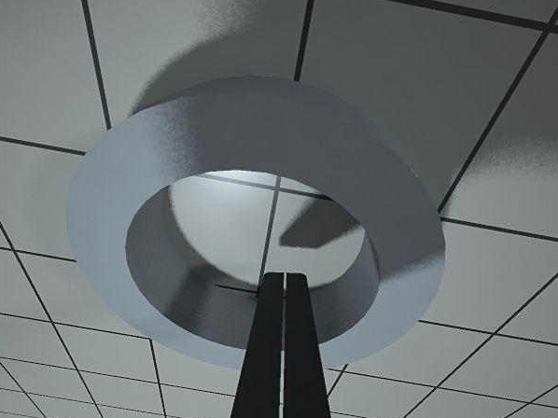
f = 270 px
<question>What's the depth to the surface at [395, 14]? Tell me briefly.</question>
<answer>Its depth is about 6.3cm.</answer>
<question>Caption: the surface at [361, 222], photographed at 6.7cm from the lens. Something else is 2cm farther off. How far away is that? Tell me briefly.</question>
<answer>That would be 8.7cm.</answer>
